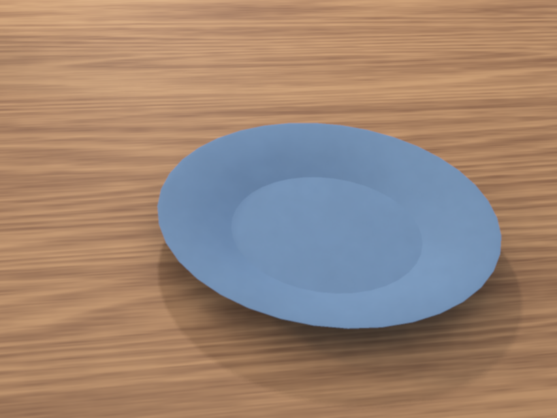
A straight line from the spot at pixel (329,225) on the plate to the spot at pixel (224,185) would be 2.5 in long.
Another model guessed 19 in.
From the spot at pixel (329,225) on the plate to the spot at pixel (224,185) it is 2.5 in.
